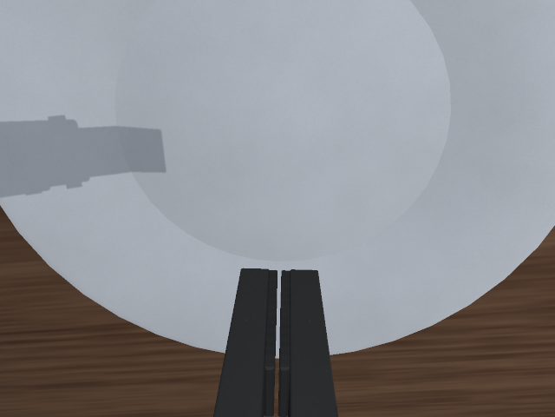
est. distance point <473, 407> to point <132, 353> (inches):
8.4
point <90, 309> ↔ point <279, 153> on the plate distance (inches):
5.5
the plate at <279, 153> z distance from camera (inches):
7.7
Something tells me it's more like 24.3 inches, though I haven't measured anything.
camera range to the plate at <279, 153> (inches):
7.7
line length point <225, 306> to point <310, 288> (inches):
4.8
